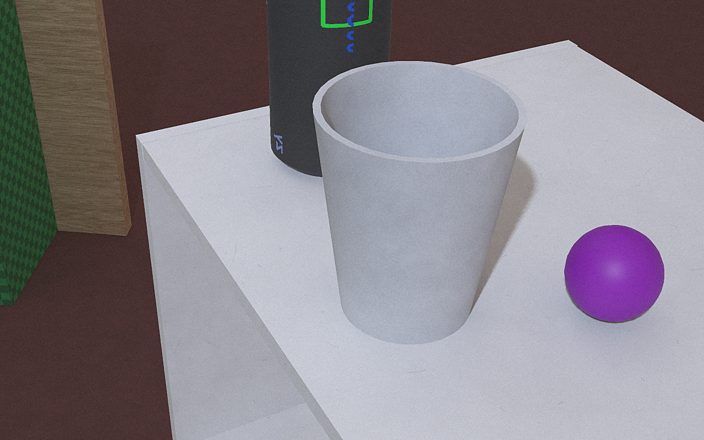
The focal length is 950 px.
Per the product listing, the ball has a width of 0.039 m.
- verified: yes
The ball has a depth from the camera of 0.377 m.
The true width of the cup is 0.068 m.
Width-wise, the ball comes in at 0.039 m.
